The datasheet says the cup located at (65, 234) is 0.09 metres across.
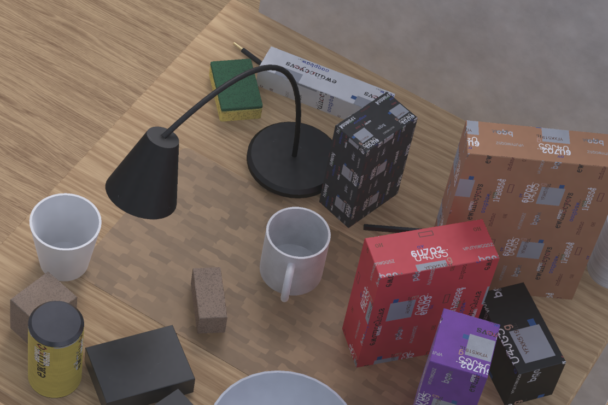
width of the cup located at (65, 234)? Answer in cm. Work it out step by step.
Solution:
True size ≈ 9.0 cm (your figure)
So the width is 9.0 cm.
